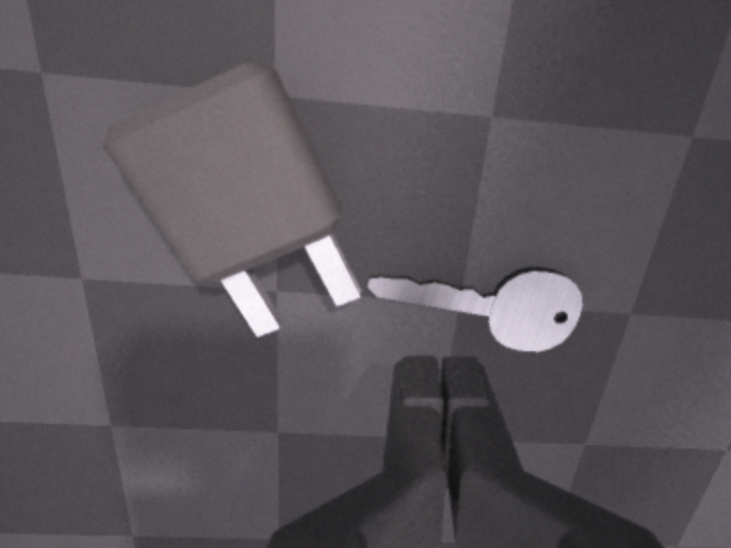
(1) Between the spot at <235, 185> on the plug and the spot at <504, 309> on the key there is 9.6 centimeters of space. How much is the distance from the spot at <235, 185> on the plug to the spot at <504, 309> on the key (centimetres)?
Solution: 9.6 cm.
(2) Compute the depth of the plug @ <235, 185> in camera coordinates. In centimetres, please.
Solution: 12.2 cm.
